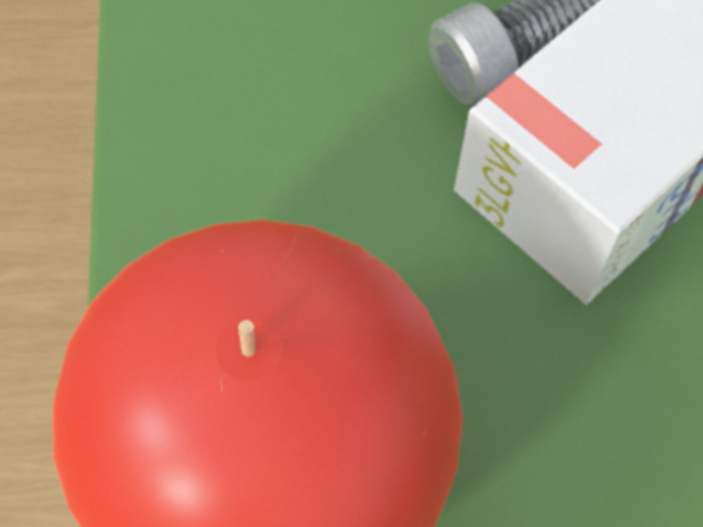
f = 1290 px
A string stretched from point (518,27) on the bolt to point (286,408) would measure 14.5 cm.
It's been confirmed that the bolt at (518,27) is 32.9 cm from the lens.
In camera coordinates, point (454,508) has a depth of 29.3 cm.
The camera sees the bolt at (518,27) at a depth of 32.9 cm.
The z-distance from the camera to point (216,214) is 32.5 cm.
